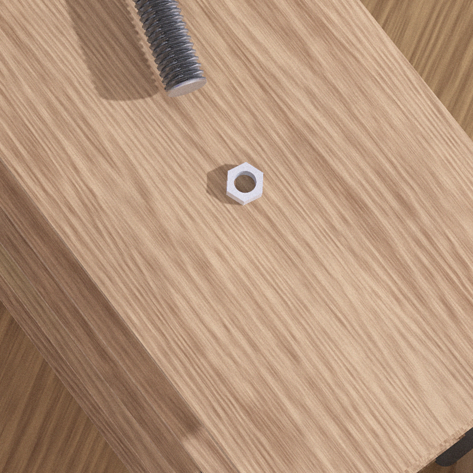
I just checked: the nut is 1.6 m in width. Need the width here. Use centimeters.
I think there's been a mix-up: it looks like 1.6 cm, not 1.6 m.

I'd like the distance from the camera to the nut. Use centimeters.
116.2 cm.

